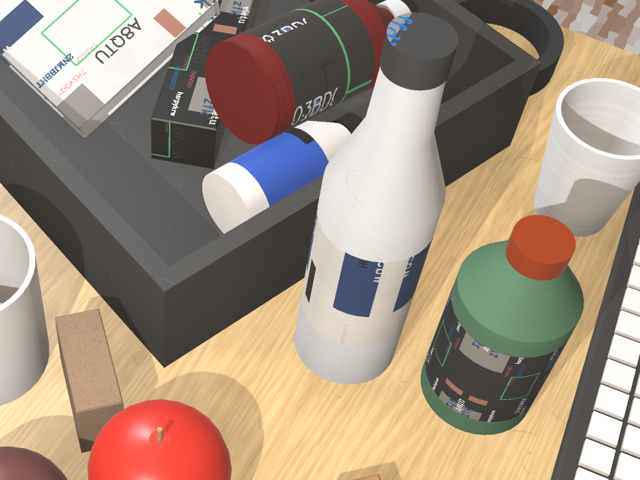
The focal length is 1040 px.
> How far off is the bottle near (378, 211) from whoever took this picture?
Roughly 486 mm.
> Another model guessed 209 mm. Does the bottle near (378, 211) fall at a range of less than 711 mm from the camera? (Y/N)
Y.
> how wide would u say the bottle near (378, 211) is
Roughly 58 mm.
